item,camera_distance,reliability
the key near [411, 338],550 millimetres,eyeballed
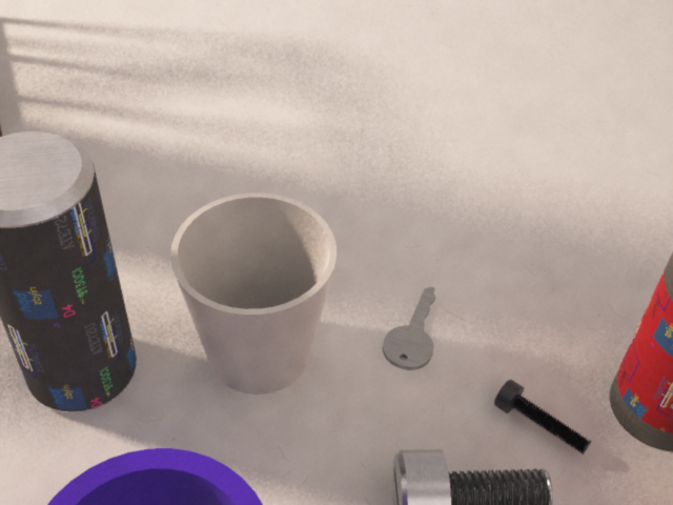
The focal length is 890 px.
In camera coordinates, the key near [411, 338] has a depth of 456 millimetres.
